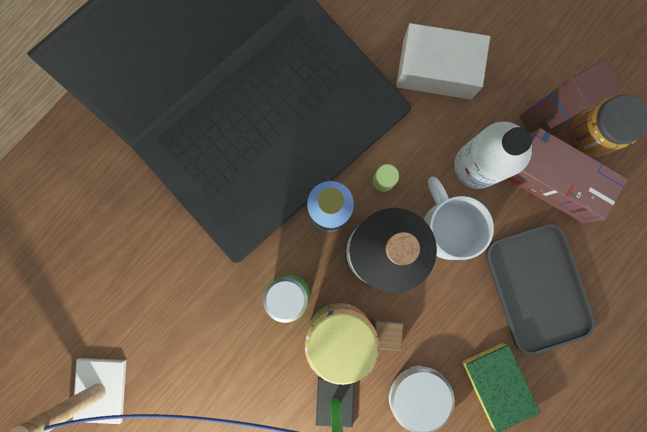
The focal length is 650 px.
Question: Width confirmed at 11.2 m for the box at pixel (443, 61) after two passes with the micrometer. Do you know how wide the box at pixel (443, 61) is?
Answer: Roughly 11.2 cm. The 11.2 m figure must have the wrong number or unit.

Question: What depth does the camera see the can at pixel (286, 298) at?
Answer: 77.5 cm

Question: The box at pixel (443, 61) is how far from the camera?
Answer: 86 cm

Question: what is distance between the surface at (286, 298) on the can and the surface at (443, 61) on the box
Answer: 37.1 cm

